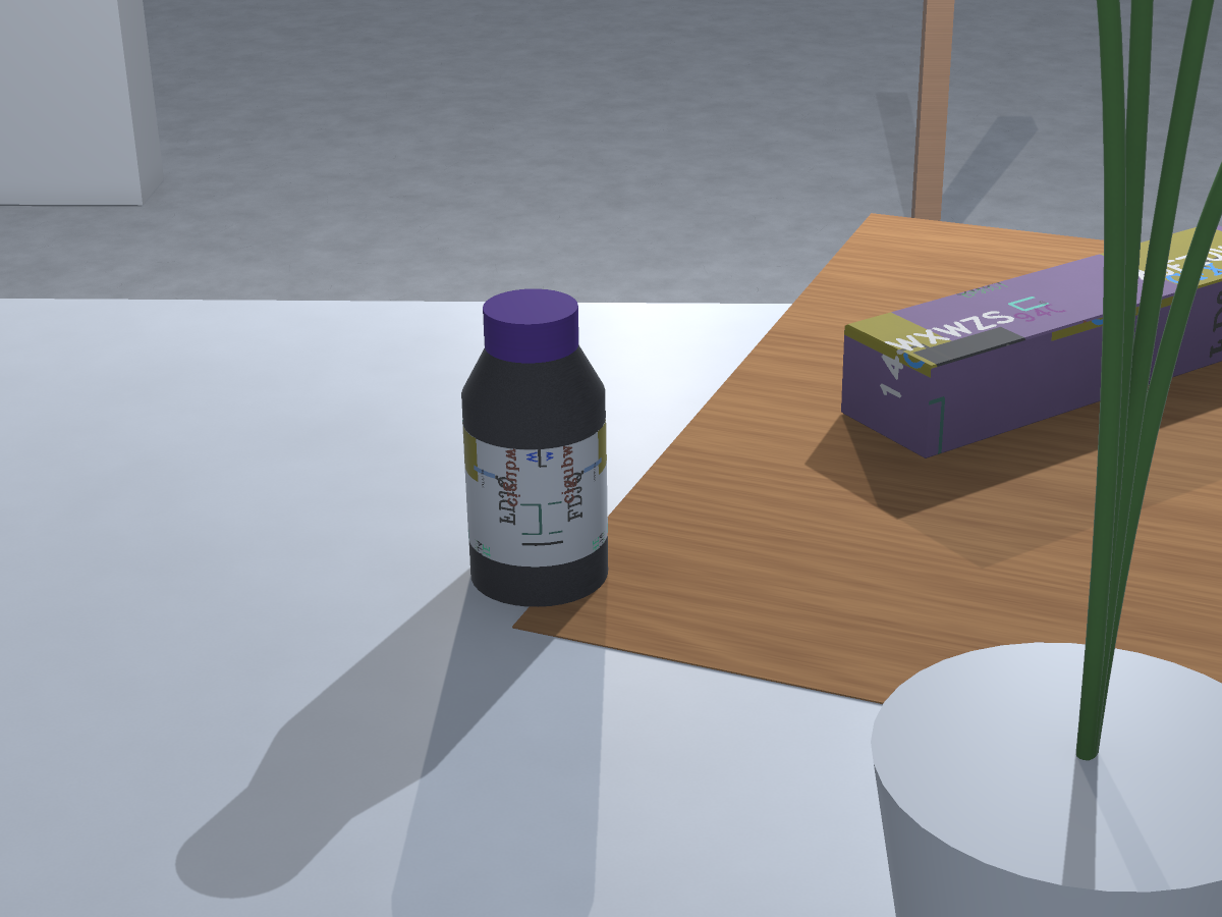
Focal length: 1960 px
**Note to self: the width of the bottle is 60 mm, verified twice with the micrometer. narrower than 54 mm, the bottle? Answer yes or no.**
no

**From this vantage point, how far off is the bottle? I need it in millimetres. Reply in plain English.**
815 mm from the camera.

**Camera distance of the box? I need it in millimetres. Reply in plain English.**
975 mm from the camera.

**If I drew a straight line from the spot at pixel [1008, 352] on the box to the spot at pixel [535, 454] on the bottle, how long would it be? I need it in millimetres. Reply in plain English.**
Straight line: 284 mm.

